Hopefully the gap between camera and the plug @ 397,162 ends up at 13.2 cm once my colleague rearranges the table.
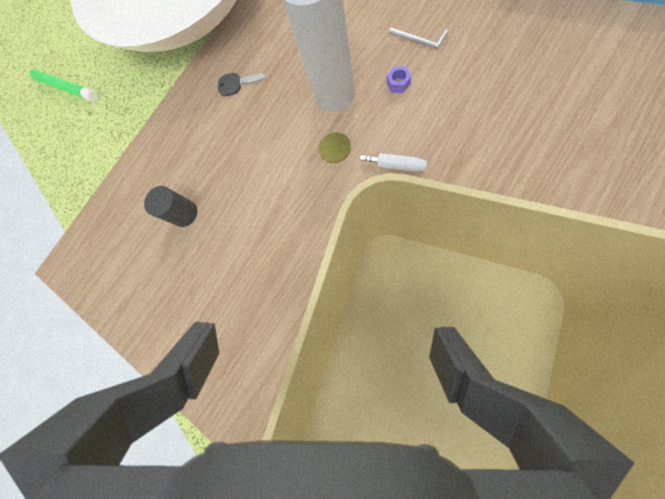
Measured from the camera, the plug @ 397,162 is 19.8 cm away.
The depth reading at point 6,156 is 122.2 cm.
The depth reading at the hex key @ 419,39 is 22.2 cm.
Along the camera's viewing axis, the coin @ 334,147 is 21.7 cm out.
